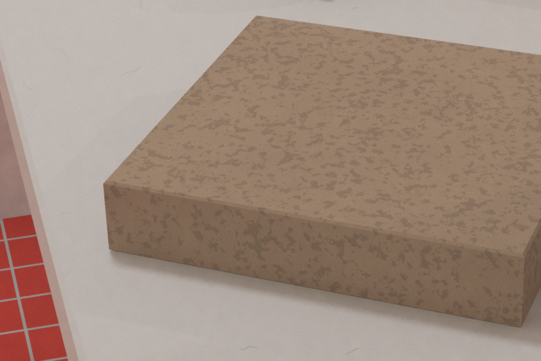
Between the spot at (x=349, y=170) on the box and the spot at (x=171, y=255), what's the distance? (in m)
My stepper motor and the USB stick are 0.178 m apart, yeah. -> approximately 0.062 m
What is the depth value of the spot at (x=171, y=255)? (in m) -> approximately 0.579 m
